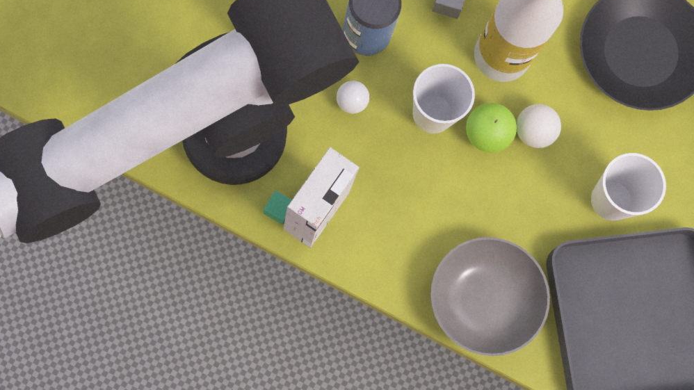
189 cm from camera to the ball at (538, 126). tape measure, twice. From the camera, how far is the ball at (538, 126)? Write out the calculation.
Distance = 189.0 cm (your figure)
There's nothing to calculate: the depth is 189.0 cm.
